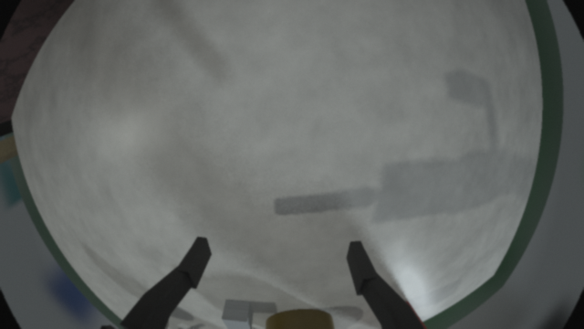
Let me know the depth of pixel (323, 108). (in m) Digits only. 0.146
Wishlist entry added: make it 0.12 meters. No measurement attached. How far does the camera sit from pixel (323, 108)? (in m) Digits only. 0.146
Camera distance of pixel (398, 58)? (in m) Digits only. 0.132
